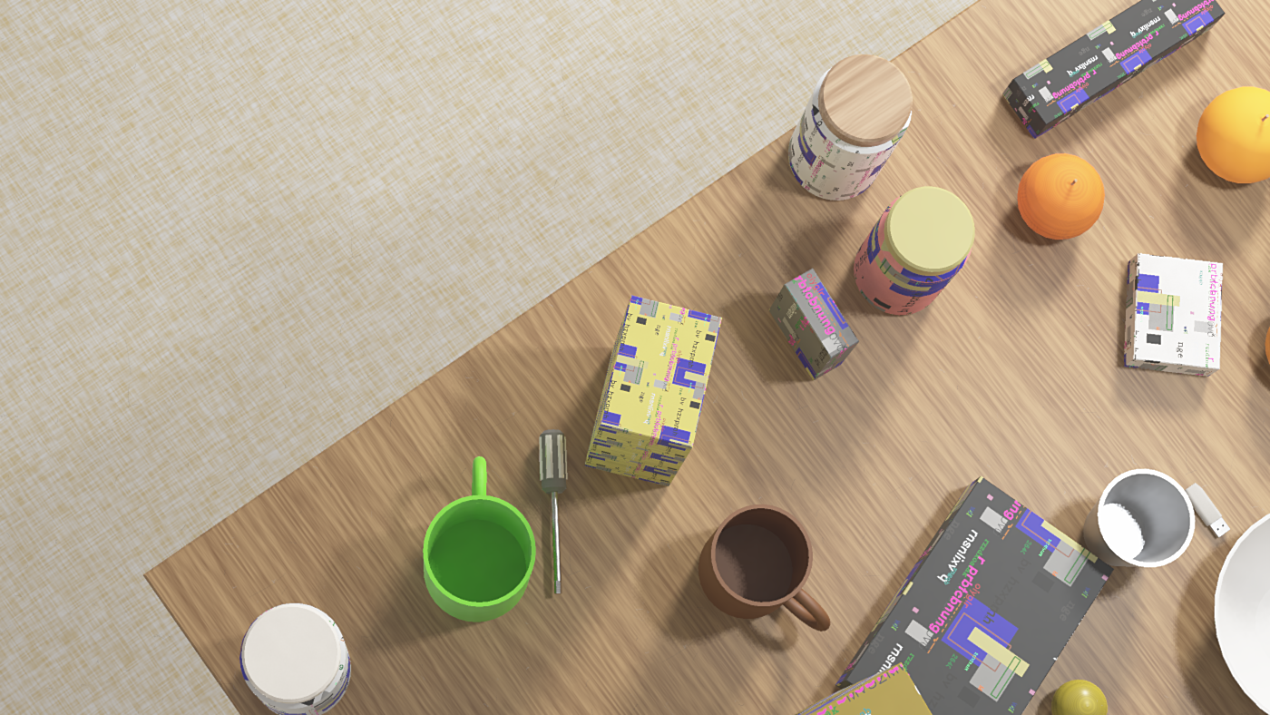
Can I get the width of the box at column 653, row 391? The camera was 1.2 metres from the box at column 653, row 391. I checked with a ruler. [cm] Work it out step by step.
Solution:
Distance from the camera = 120.0 cm (from the question)
Opposite edges: (605, 380), (701, 403)
Apparent size = √((701 - 605)² + (403 - 380)²) = 99 px
Focal length ≈ 2150 px
Real size = distance from the camera · apparent size / focal length = 120.0 · 99 / 2150 = 5.5 cm
